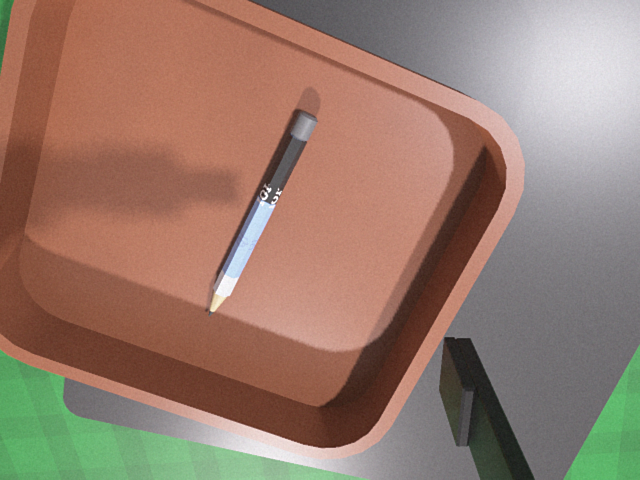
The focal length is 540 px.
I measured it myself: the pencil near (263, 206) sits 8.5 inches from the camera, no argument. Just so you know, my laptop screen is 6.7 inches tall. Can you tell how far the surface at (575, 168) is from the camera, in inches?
That's 8.6 inches.

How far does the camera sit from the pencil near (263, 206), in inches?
That's 8.5 inches.

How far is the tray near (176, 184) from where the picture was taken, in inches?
The camera is 8.7 inches from the tray near (176, 184).

